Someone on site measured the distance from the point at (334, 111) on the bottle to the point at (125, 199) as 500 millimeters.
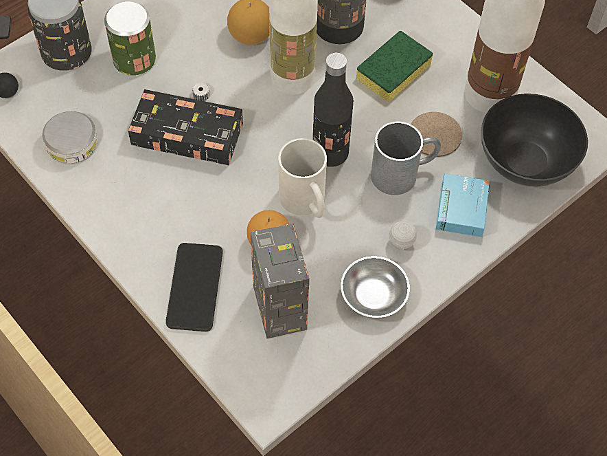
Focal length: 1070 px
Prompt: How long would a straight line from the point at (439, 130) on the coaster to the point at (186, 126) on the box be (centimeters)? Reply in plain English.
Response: The point at (439, 130) on the coaster and the point at (186, 126) on the box are 57 centimeters apart.

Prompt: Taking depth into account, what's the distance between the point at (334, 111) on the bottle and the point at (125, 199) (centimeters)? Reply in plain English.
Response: A straight line from the point at (334, 111) on the bottle to the point at (125, 199) would be 50 centimeters long.

